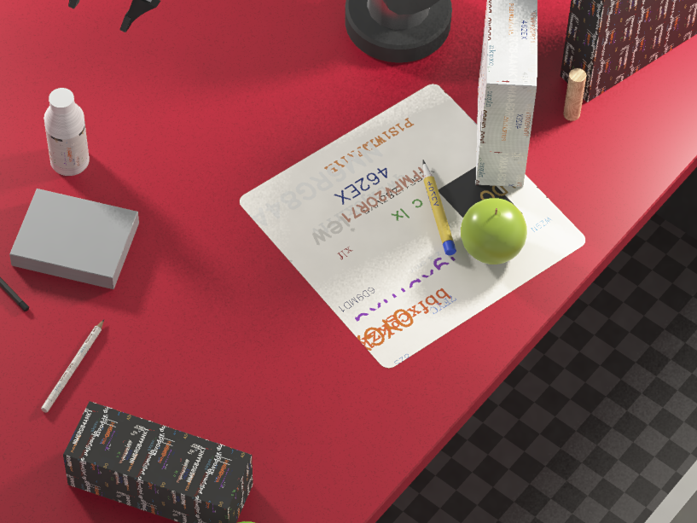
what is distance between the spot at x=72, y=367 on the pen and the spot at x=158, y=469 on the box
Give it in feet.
0.7 ft

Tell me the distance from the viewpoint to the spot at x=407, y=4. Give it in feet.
9.9 ft

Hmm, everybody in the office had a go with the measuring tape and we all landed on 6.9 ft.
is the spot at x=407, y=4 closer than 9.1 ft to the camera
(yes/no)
Yes

